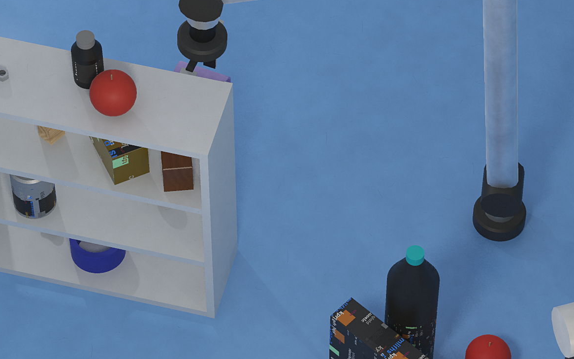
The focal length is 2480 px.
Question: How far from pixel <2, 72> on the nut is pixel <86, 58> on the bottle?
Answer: 16 centimetres

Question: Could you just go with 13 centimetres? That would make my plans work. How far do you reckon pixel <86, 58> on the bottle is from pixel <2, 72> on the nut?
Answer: 16 centimetres

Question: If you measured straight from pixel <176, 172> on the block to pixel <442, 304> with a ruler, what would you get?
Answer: 59 centimetres

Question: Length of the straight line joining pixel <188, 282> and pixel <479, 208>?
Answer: 54 centimetres

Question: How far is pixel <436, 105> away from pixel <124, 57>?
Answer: 60 centimetres

